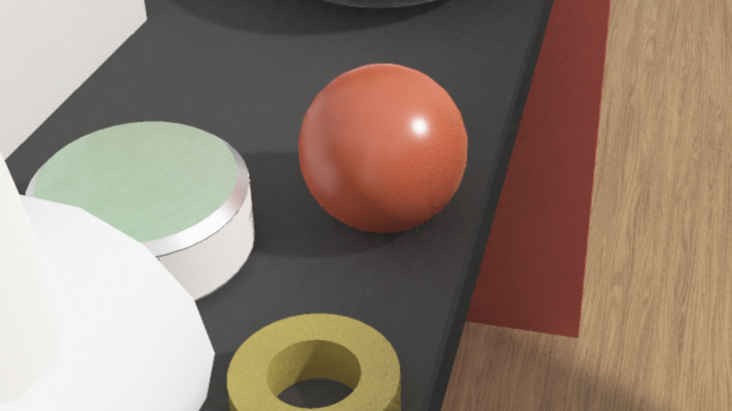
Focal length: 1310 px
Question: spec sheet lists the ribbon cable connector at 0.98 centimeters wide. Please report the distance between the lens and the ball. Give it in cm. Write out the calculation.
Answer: True size ≈ 6.5 cm
Opposite edges: (323, 207), (443, 88)
Apparent size = √((443 − 323)² + (207 − 88)²) = 169 px
Depth = focal length × true size / apparent size = 1310 × 6.5 / 169 = 50.4 cm
